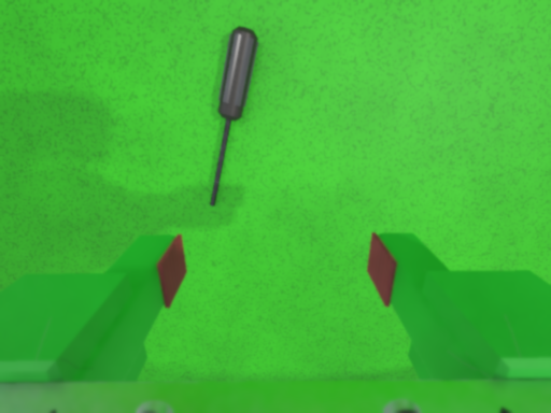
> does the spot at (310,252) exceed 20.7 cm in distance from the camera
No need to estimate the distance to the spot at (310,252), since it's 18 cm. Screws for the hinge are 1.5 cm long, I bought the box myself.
No
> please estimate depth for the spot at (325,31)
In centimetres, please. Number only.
13.9
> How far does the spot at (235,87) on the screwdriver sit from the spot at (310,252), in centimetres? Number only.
10.5
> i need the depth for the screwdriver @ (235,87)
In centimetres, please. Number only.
13.7
